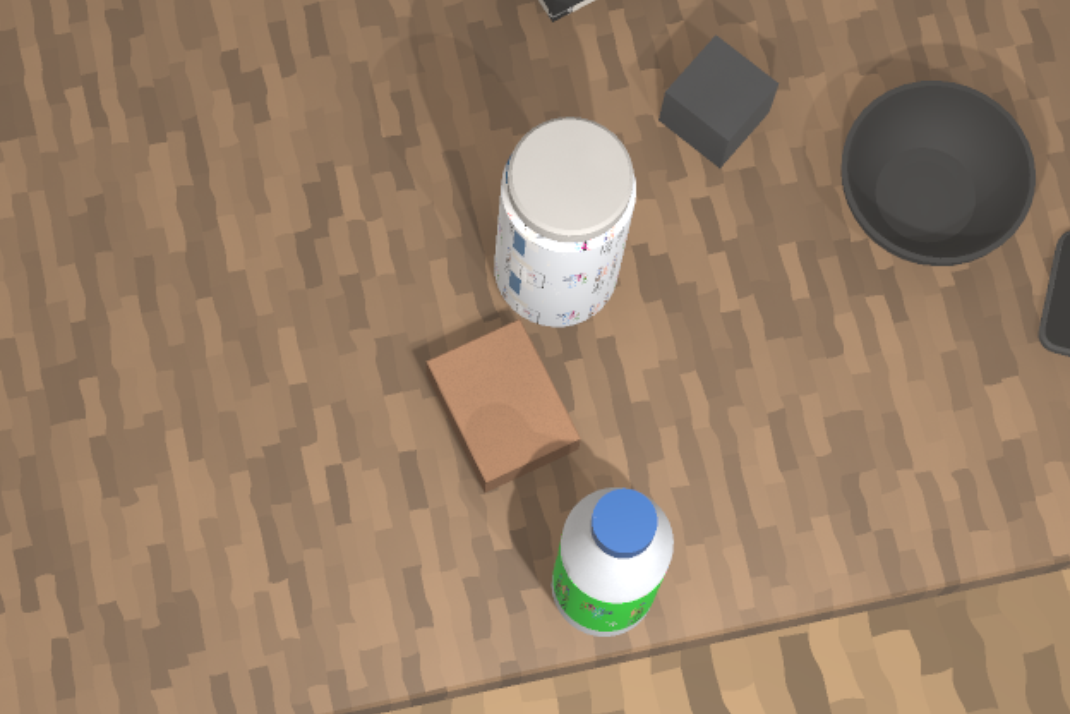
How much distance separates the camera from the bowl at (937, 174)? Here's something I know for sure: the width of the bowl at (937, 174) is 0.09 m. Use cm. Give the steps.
Real span ≈ 9.0 cm, as given
Endpoints: (842, 173), (1034, 173)
Span in pixels = 1034 - 842 = 192 px
Focal length ≈ 2720 px
Distance from the camera = focal length * real span / span in pixels = 2720 * 9.0 / 192 = 127.5 cm
